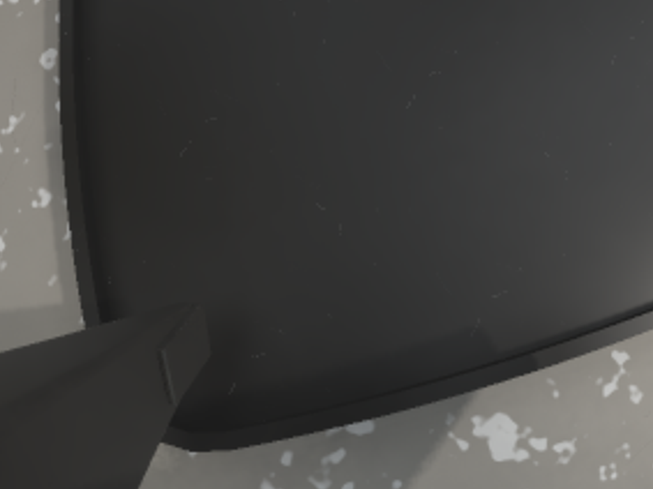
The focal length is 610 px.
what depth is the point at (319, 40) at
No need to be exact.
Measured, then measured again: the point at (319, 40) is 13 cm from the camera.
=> The camera depth at the point at (319, 40) is 13 cm.
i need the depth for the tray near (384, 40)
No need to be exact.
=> The camera is separated from the tray near (384, 40) by 13 cm.
